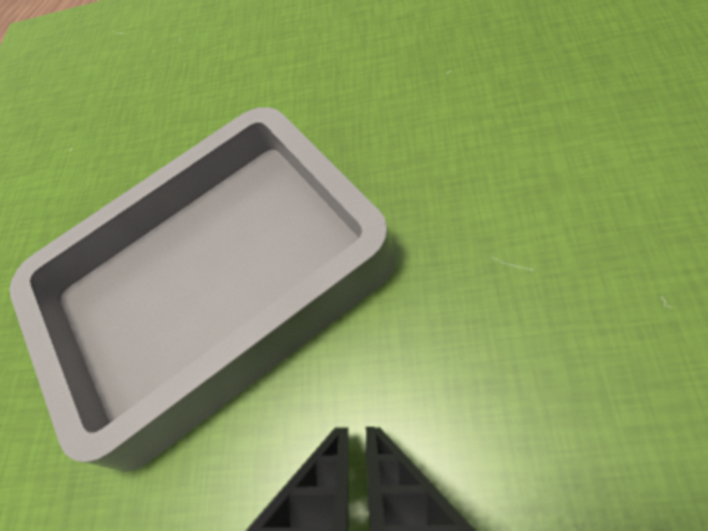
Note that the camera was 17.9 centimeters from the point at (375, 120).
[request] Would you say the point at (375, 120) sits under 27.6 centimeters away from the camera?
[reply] Yes
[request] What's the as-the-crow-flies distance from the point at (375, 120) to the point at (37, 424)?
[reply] 14.1 centimeters
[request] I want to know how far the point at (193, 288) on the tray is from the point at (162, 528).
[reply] 6.5 centimeters
